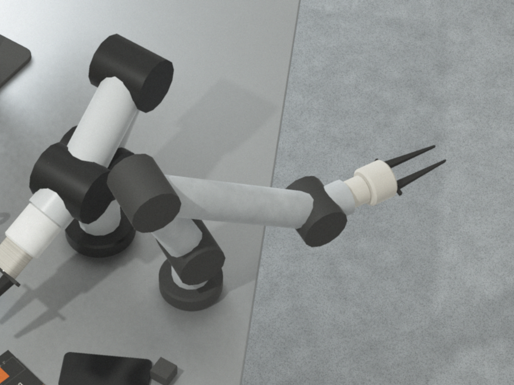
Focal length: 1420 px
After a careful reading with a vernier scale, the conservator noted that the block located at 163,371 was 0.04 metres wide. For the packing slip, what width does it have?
In reality, the block located at 163,371 is 0.04 metres wide.
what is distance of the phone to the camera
The z-distance from the camera to the phone is 2.45 metres.
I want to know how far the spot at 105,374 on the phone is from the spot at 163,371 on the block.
Measured point to point, the spot at 105,374 on the phone and the spot at 163,371 on the block are 0.1 metres apart.
